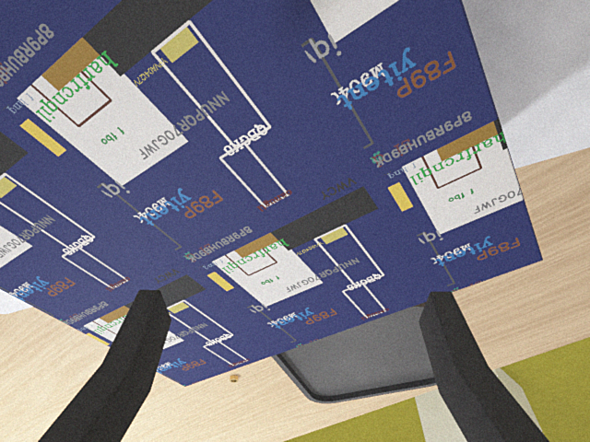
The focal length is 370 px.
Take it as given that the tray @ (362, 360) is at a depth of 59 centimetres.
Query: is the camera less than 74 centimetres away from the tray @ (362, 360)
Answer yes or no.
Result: Yes
